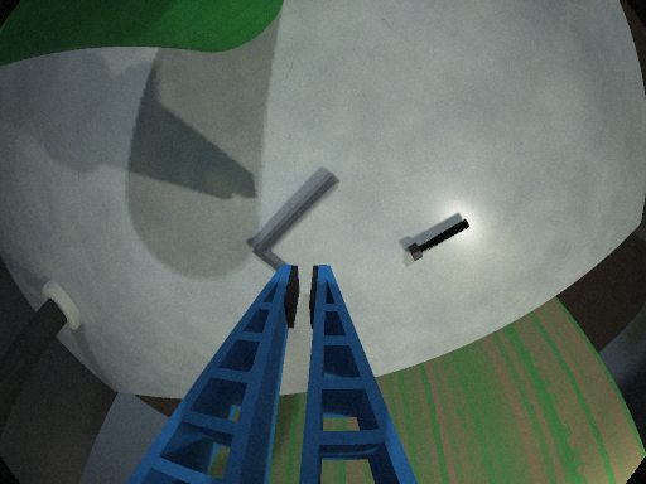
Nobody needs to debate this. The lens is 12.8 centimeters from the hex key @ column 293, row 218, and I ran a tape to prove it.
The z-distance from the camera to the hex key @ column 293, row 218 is 12.8 centimeters.
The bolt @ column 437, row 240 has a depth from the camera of 13.1 centimeters.
